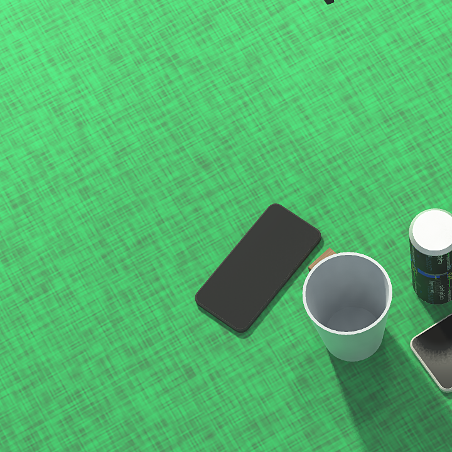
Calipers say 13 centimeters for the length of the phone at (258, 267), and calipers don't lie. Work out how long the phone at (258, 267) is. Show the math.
Actual size = 13.0 cm, as given
So the length is 13.0 cm.
